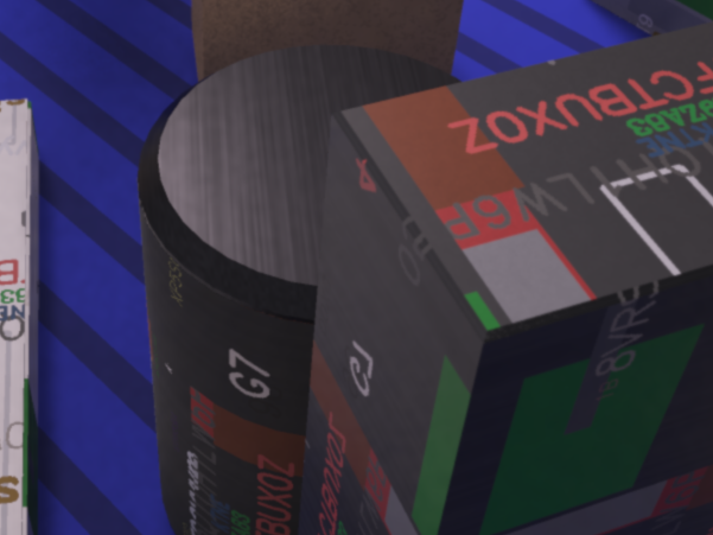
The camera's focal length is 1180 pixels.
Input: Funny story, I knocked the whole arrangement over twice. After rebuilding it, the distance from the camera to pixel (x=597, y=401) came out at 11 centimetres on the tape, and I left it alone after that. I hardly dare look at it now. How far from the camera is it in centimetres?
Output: 11 centimetres
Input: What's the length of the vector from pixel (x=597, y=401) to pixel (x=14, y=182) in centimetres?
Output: 19 centimetres
